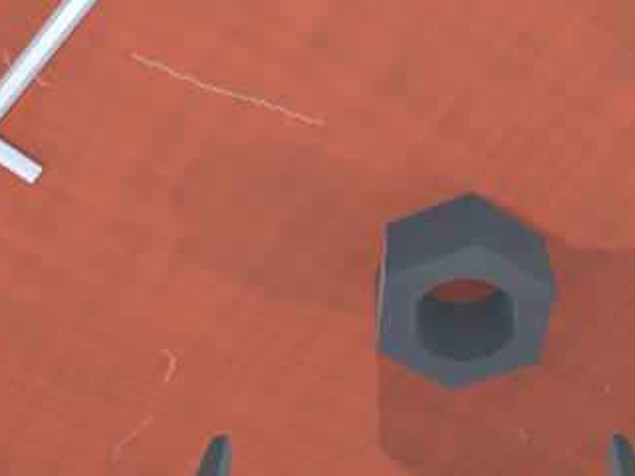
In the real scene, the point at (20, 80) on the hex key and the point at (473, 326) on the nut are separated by 11.7 centimeters, point to point.
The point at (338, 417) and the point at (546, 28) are 12.7 centimeters apart.
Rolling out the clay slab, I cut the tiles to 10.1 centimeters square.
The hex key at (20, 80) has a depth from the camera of 18.7 centimeters.
